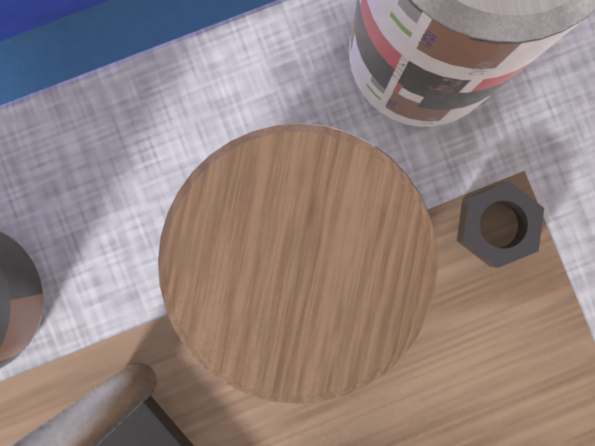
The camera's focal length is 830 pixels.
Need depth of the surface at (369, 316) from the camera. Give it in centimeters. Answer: 17.5 cm
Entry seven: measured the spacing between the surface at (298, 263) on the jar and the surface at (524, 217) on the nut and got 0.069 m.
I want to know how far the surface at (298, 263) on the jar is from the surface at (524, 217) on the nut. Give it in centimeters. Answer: 6.9 cm
